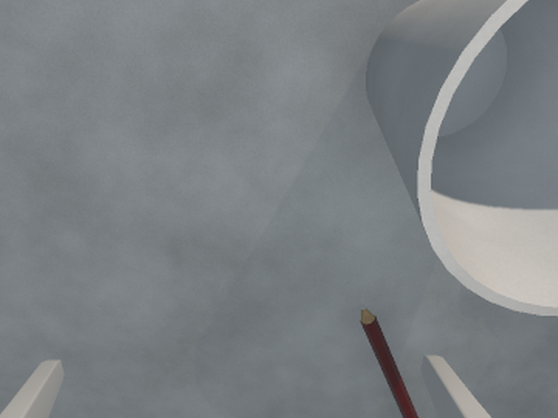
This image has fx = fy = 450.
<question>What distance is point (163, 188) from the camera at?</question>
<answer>0.224 m</answer>
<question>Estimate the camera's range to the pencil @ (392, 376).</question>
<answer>0.276 m</answer>
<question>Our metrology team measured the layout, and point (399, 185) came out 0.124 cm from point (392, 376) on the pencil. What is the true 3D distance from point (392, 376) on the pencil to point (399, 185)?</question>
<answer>That 0.124 cm doesn't fit this picture. I'd estimate 0.124 m.</answer>
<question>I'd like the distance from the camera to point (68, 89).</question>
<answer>0.201 m</answer>
